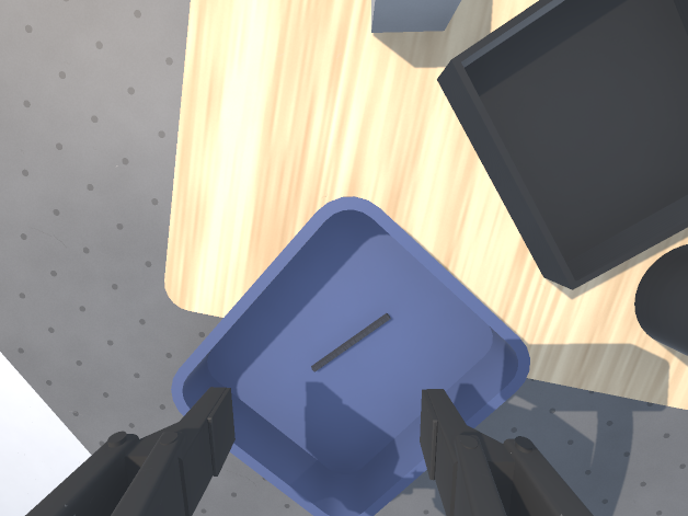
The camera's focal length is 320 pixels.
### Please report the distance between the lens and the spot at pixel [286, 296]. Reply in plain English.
16.3 cm from the camera.

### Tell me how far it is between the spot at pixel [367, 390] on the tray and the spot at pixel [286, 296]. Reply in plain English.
About 6.7 cm apart.

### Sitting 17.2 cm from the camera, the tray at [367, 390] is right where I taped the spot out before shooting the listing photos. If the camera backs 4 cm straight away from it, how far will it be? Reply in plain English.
That would be 21.2 cm.

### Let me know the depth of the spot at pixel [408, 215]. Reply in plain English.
15.7 cm from the camera.

